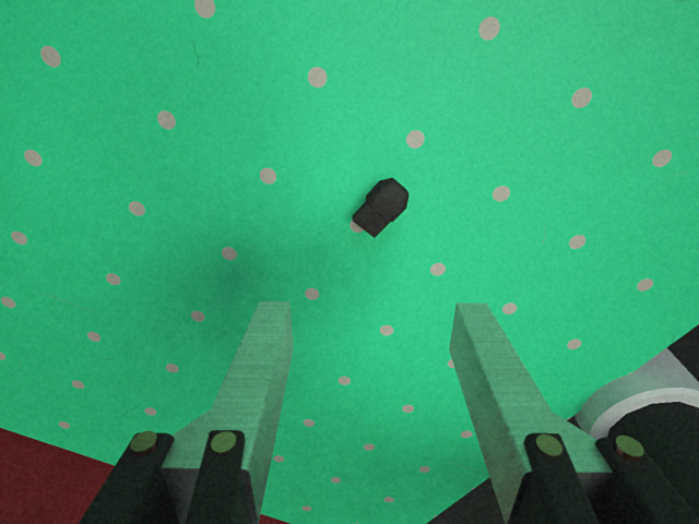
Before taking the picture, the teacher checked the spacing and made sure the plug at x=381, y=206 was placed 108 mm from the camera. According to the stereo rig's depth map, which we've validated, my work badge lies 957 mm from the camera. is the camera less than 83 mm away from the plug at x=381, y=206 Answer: No.
